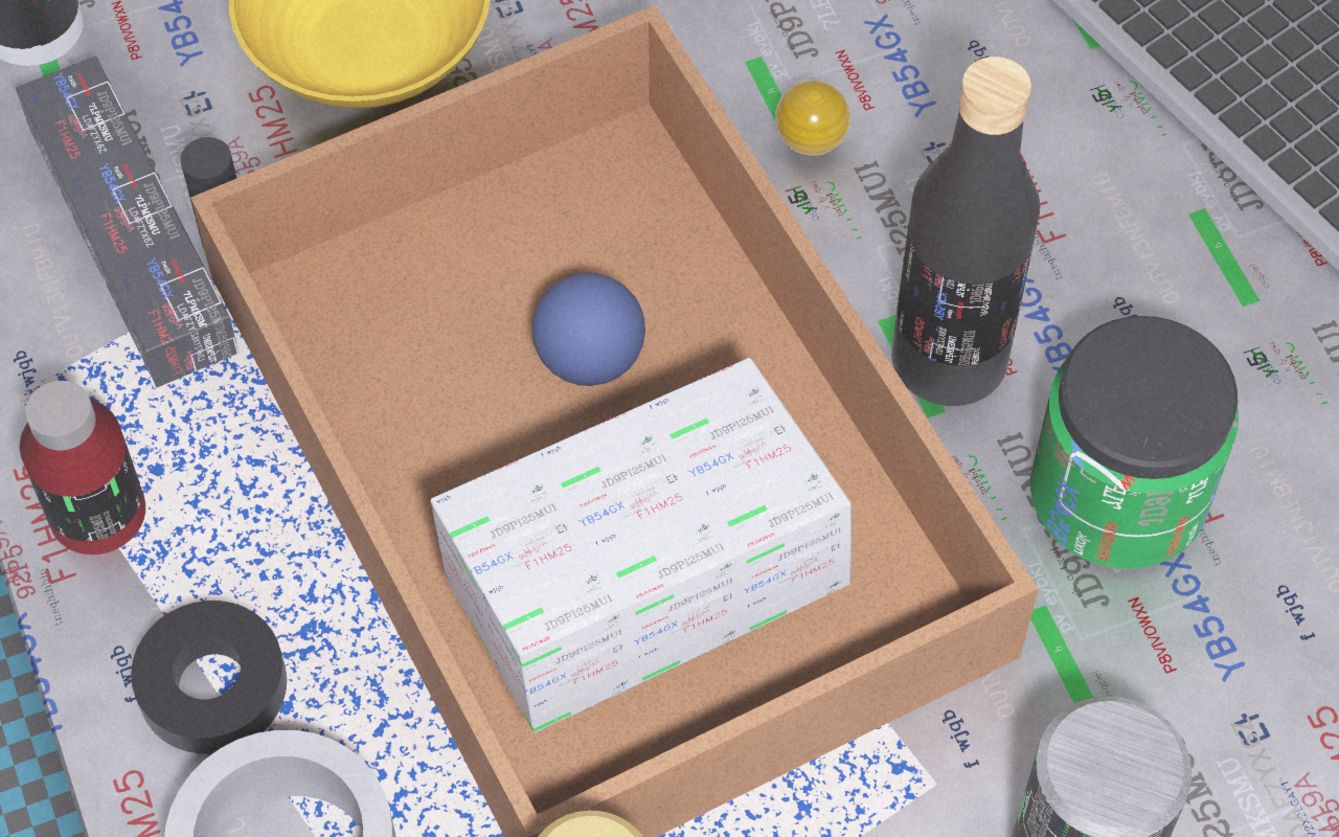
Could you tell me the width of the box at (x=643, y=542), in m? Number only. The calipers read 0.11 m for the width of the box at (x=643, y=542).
0.11
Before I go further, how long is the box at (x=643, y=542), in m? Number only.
0.17
